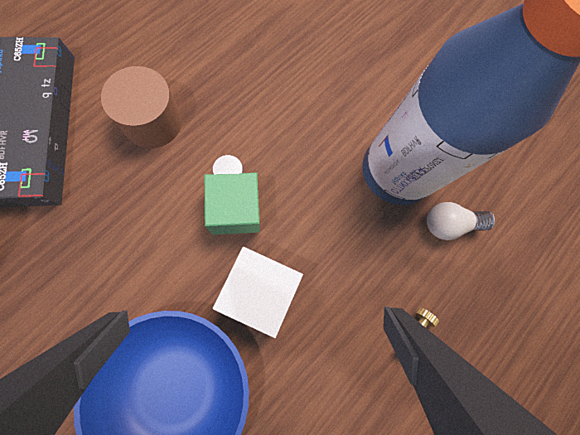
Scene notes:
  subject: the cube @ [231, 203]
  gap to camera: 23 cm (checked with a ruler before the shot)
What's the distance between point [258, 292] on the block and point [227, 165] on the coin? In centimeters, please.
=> 11.1 cm
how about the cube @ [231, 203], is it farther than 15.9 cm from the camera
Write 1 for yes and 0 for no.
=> 1
